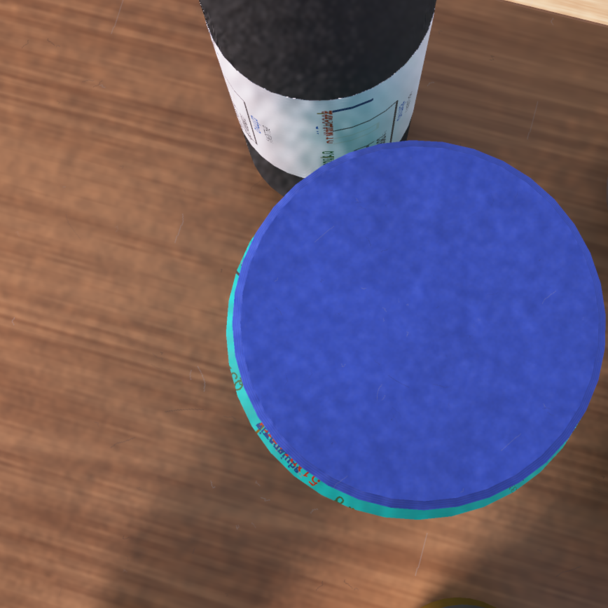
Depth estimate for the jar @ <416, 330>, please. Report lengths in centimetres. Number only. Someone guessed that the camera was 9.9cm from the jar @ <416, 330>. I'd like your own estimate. 20.5
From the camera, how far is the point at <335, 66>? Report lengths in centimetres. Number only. 21.8
